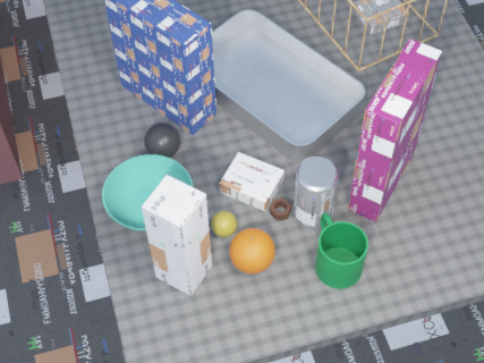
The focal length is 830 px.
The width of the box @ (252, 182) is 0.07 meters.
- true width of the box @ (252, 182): 0.07 meters
